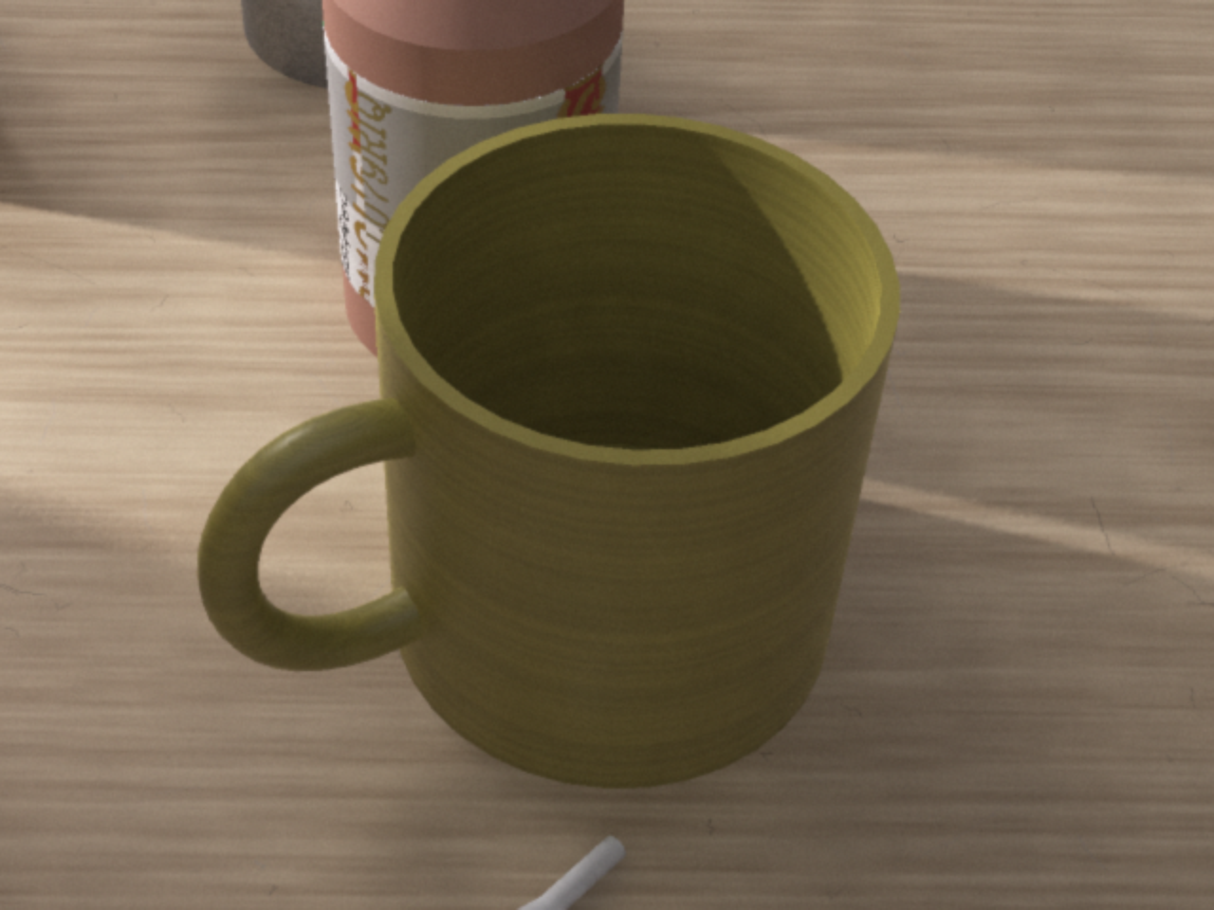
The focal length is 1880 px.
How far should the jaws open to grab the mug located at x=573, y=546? 8.5 centimeters
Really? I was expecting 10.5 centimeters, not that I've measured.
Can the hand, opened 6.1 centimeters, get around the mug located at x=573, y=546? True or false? false
